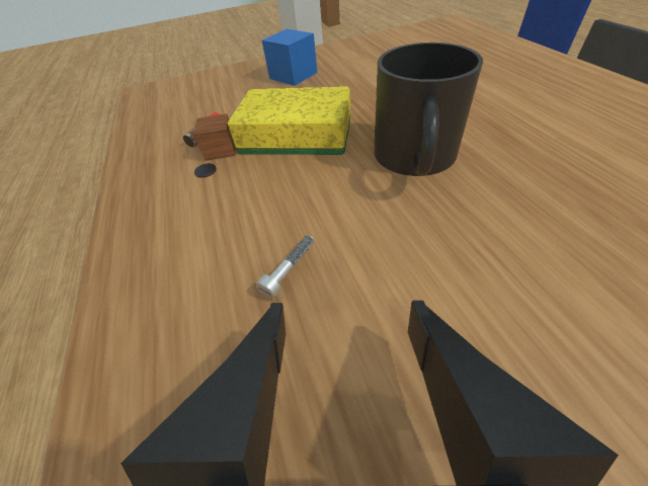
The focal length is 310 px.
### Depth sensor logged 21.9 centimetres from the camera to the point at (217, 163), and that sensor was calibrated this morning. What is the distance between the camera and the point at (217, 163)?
21.9 centimetres.

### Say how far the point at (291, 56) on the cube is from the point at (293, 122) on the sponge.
About 11.5 centimetres.

